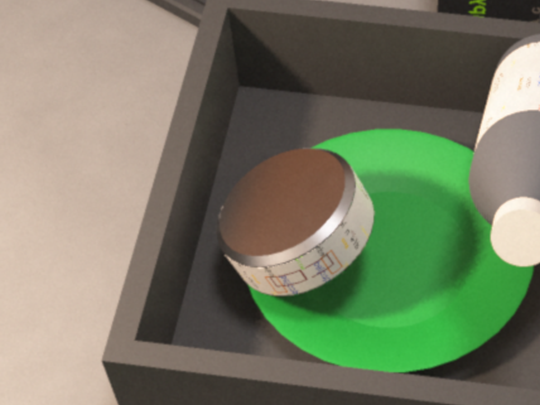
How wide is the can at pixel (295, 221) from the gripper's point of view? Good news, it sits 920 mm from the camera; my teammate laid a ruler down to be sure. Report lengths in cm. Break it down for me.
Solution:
Distance from the camera = 92.0 cm (your figure)
Edges: (236, 266), (356, 176)
Apparent size = √((356 - 236)² + (266 - 176)²) = 150 px
Focal length ≈ 1360 px
Physical size = distance from the camera · apparent size / focal length = 92.0 · 150 / 1360 = 10.1 cm
